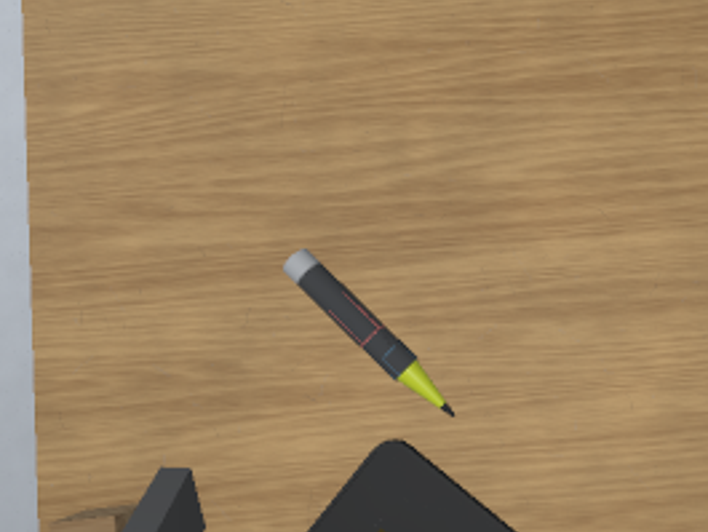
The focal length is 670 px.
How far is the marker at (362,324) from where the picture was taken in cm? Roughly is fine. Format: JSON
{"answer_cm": 38}
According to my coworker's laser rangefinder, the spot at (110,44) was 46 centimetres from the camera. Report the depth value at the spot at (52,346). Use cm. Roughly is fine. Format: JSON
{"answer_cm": 44}
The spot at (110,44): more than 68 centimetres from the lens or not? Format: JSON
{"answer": false}
